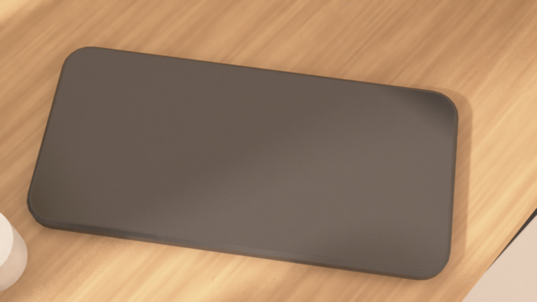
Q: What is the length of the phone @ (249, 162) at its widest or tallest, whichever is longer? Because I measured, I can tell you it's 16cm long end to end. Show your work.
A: Actual size ~ 16.0 cm, as given
There's nothing to calculate: the length is 16.0 cm.
